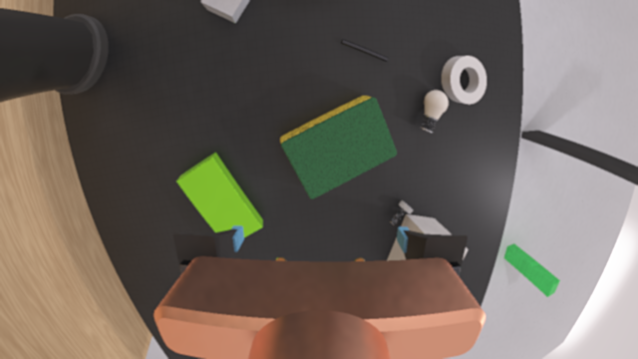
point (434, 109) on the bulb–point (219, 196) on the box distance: 9.9 inches
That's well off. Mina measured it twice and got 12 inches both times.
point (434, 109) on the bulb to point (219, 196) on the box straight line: 12 inches
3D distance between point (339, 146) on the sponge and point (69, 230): 23.7 inches
